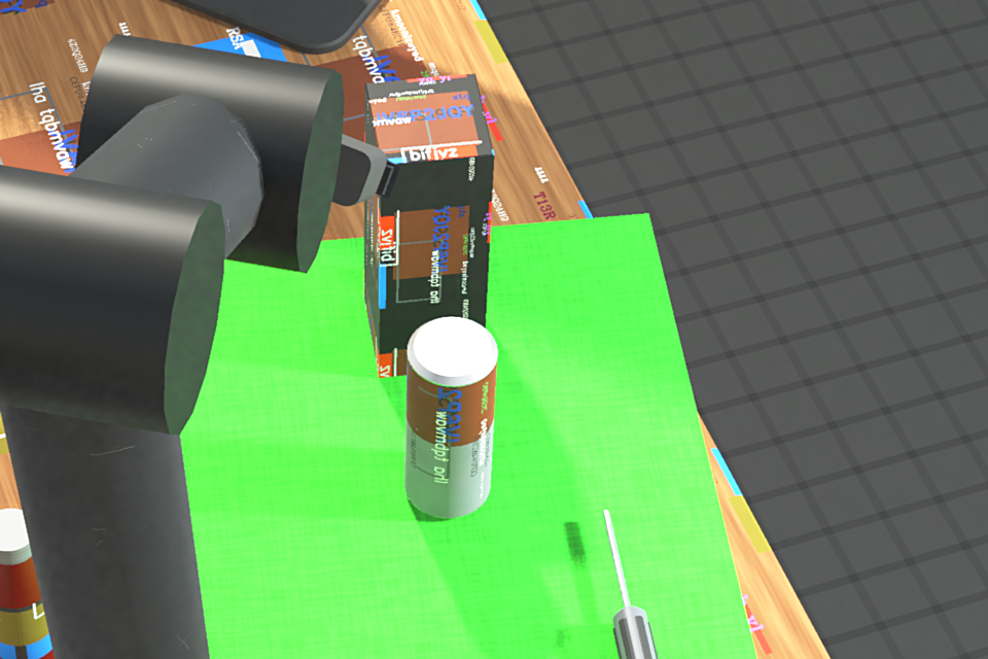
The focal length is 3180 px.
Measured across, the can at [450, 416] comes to 0.05 meters.
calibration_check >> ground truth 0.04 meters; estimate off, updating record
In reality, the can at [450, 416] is 0.04 meters wide.
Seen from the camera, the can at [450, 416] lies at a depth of 1.44 meters.
